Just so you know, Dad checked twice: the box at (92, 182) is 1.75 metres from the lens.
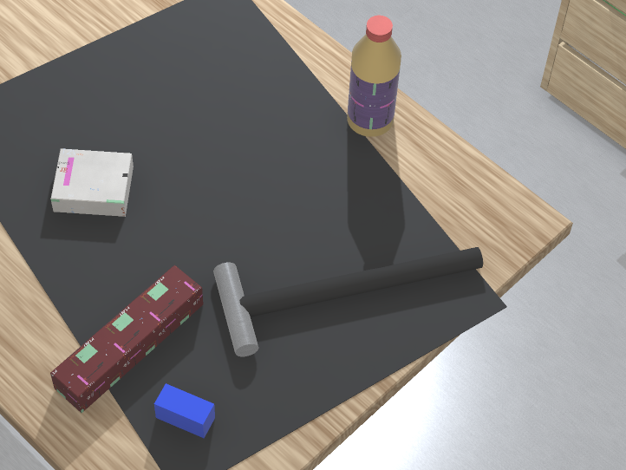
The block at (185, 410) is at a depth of 1.58 metres.
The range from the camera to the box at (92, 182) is 1.75 metres.
